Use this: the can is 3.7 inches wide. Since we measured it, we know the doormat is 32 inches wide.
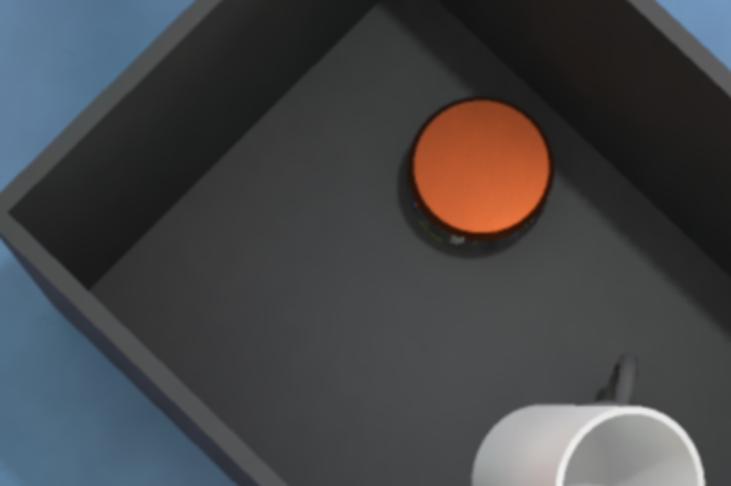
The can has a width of 3.7 inches.
